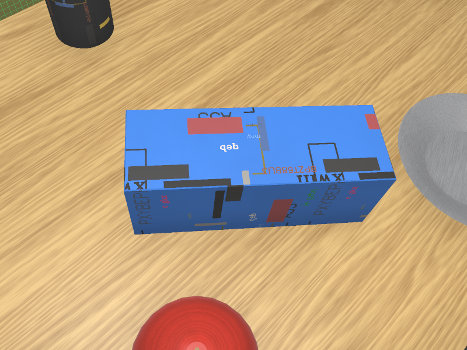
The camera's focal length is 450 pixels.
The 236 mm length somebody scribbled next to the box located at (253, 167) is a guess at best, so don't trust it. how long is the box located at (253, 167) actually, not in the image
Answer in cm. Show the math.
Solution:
Distance ≈ 32.5 cm
Endpoints: (124, 172), (392, 166)
Apparent span = sqrt((392 - 124)^2 + (172 - 166)^2) = 268 px
Real span = distance * apparent span / focal length = 32.5 * 268 / 450 = 19.4 cm
